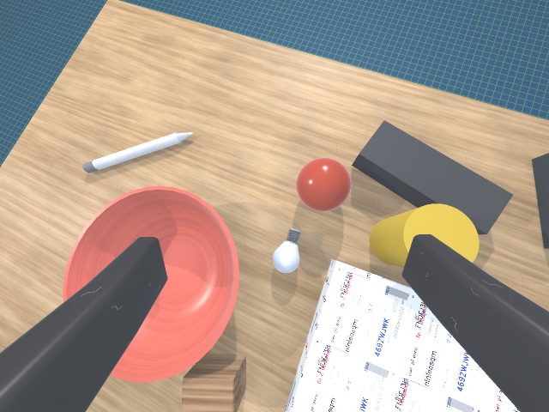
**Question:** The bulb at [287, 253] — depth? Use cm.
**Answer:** Around 18 centimeters

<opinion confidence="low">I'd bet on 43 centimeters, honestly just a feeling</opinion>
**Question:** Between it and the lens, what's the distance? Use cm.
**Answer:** Around 18 centimeters

